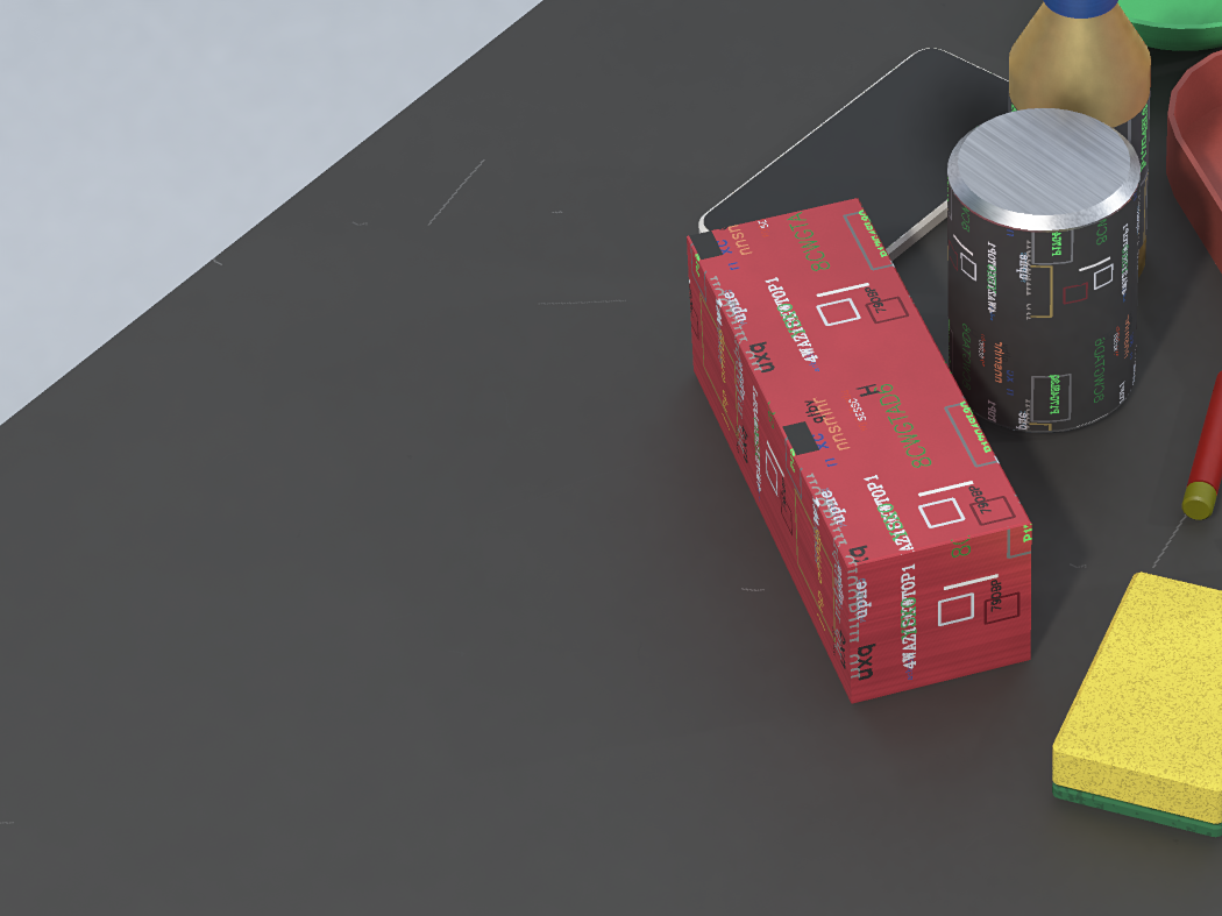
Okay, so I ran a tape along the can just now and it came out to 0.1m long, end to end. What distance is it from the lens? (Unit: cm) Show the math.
True span ≈ 10.0 cm (from the question)
Edges: (1043, 108), (1043, 432)
Span in the image = 432 − 108 = 324 px
Focal length ≈ 5010 px
Depth = focal length × true span / span in the image = 5010 × 10.0 / 324 = 154.6 cm
